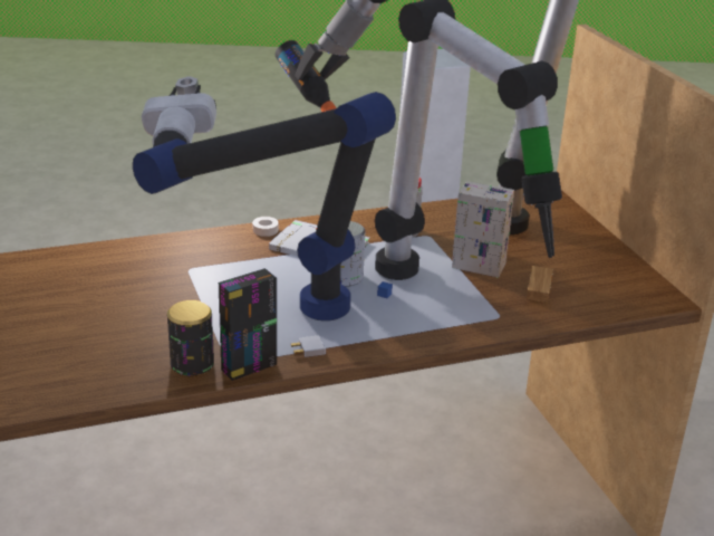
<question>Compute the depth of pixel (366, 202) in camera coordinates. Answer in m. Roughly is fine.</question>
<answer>3.8 m from the camera.</answer>
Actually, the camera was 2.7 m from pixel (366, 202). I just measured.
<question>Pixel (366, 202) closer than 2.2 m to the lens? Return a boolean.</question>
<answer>false</answer>
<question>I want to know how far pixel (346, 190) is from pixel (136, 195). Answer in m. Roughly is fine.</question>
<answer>I get 1.5 m.</answer>
